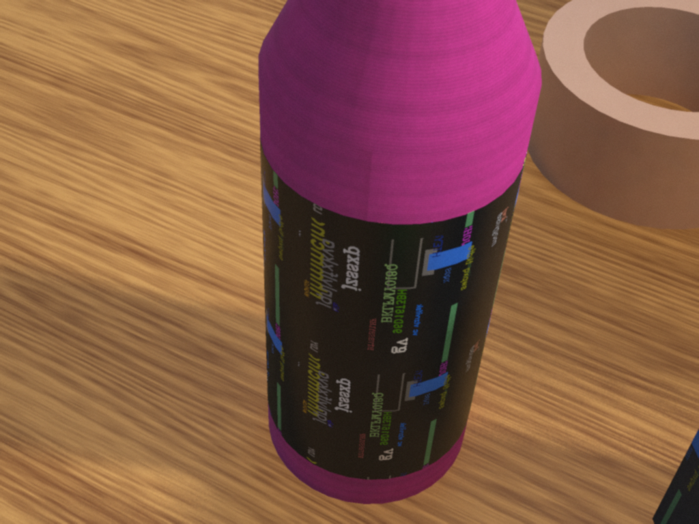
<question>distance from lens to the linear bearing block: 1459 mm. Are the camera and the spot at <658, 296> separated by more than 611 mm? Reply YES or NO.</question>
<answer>NO</answer>
